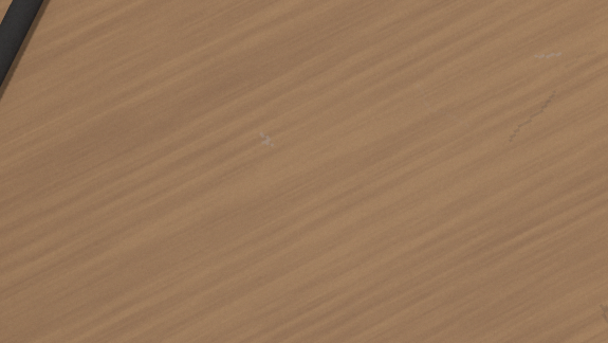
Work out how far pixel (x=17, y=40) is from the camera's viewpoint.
41.2 centimetres.

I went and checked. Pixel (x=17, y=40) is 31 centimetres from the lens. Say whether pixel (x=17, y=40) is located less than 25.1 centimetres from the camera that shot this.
Nope.

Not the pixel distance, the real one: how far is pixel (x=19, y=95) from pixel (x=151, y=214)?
2.5 centimetres.

